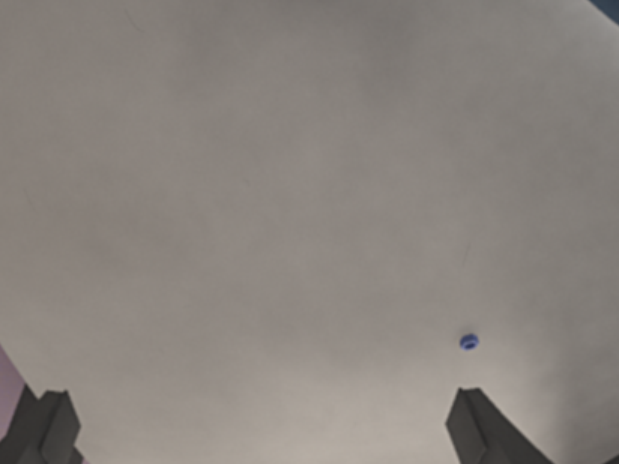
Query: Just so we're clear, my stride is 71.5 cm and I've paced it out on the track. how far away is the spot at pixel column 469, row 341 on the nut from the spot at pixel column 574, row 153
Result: Estimated: 12.3 cm.
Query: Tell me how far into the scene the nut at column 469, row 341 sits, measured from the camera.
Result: That's 23.8 cm.
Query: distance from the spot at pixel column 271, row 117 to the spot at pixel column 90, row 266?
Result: Looks like 12.4 cm.
